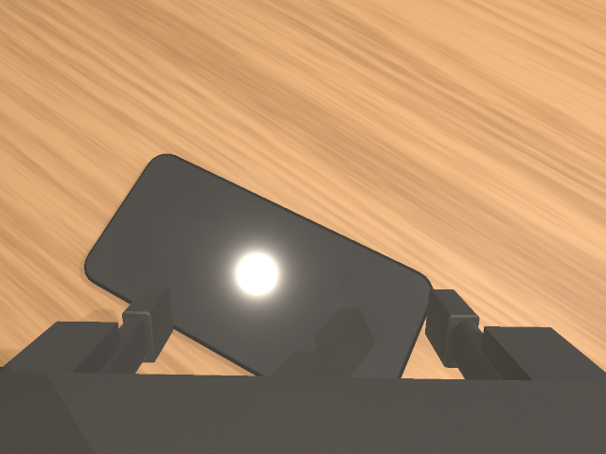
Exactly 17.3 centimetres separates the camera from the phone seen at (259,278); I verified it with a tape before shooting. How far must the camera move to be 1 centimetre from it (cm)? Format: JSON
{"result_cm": 16.3}
